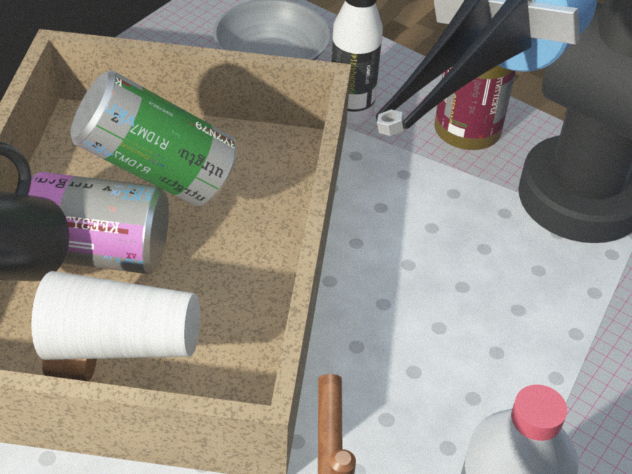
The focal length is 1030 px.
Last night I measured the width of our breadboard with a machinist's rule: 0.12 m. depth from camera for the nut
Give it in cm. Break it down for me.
Physical span ≈ 1.3 cm
Edges: (377, 122), (402, 122)
Span in the image = 402 - 377 = 25 px
Depth = focal length × physical span / span in the image = 1030 × 1.3 / 25 = 53.6 cm
